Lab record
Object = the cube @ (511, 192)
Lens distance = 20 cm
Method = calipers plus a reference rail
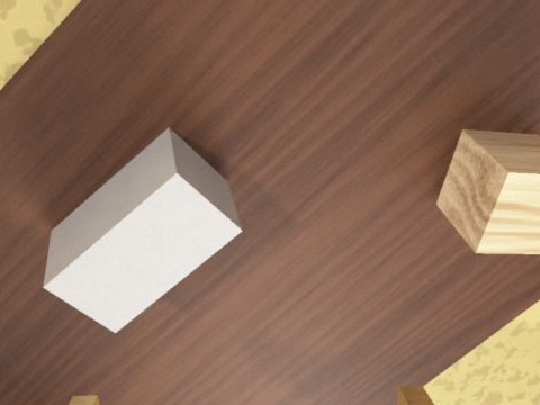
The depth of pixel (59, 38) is 17.6 cm.
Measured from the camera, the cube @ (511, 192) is 20 cm away.
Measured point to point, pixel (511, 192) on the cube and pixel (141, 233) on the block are 11.7 cm apart.
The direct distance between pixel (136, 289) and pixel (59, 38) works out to 7.7 cm.
